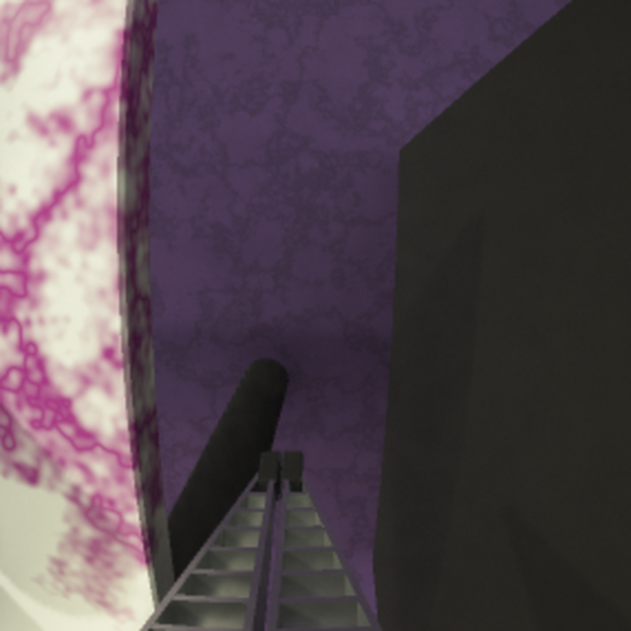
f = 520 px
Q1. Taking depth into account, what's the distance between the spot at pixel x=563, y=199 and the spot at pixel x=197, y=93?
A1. Approximately 845 mm

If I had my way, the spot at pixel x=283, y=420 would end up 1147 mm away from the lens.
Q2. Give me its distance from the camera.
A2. Approximately 1045 mm

